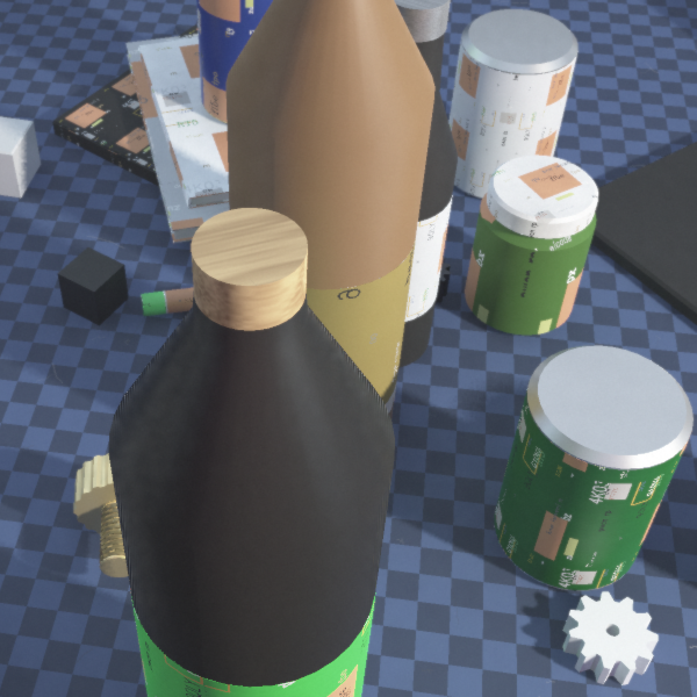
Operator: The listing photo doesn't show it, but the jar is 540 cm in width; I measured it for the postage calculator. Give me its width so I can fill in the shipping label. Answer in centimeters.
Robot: I think there's been a mix-up: it looks like 6.4 cm, not 540 cm.
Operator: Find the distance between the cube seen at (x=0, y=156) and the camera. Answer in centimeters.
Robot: 76.7 cm.
